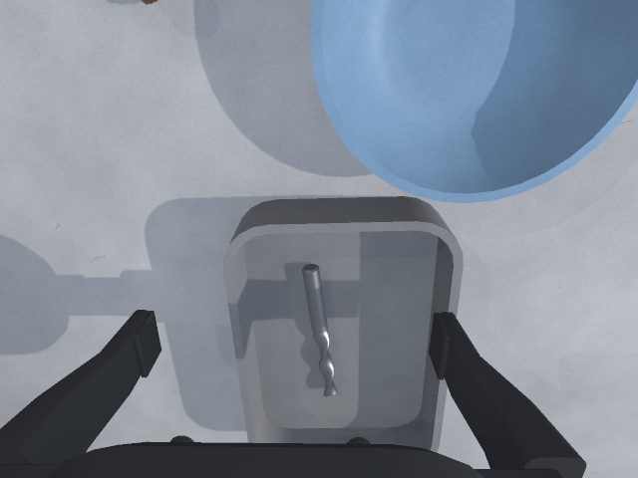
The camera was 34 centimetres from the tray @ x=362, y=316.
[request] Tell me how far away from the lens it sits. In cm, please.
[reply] 34 centimeters
